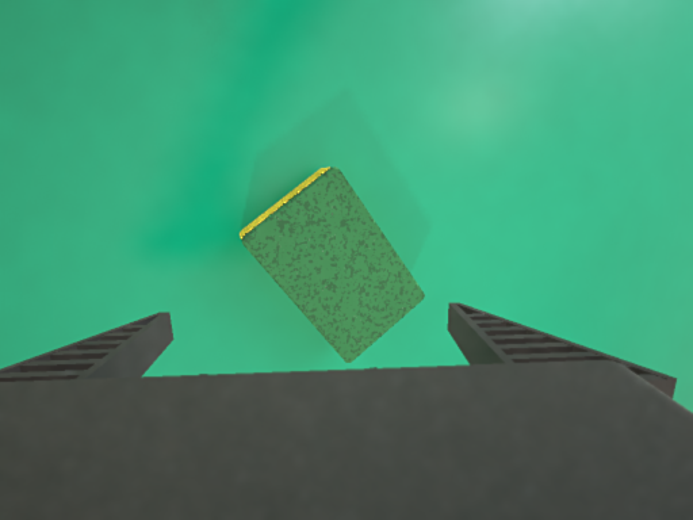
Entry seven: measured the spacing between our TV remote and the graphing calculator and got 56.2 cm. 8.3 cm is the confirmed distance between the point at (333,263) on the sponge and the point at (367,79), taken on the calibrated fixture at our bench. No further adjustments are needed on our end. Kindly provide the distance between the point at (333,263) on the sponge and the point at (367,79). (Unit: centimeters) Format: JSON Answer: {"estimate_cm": 8.3}
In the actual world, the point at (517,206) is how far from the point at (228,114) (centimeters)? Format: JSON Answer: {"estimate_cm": 15.5}
